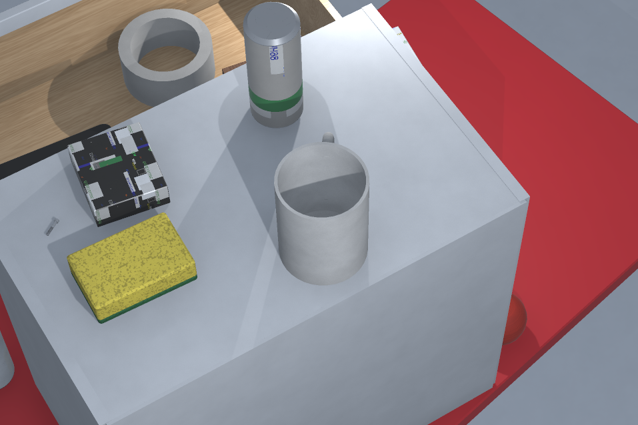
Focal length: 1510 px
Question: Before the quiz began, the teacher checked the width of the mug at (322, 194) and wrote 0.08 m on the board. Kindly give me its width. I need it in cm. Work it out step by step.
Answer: Physical size ≈ 8.0 cm (your figure)
Answer: 8.0 cm
